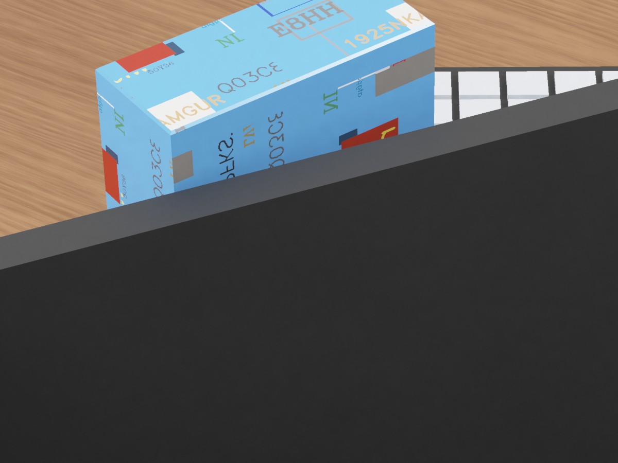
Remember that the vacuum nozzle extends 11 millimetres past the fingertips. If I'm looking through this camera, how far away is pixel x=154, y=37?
The camera is 1105 millimetres from pixel x=154, y=37.
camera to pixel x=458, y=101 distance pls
That's 1040 millimetres.
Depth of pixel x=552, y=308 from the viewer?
I'd estimate 804 millimetres.
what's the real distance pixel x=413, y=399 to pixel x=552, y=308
The distance is about 51 millimetres.
